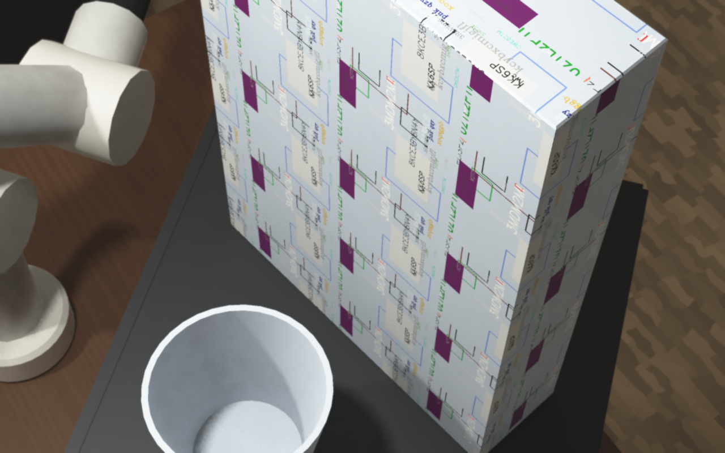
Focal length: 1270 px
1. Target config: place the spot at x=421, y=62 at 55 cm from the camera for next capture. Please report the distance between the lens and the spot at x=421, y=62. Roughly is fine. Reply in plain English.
It's 46 cm away.
